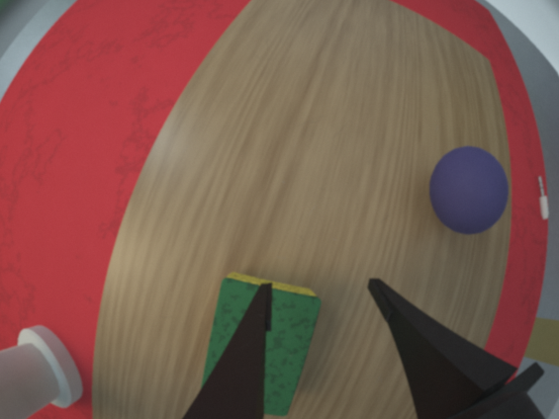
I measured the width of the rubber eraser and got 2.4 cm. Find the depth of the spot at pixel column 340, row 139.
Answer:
17.2 cm
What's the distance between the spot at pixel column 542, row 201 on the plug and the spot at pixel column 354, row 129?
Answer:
31 cm
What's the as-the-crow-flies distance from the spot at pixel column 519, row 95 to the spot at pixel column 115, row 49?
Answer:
61.8 cm
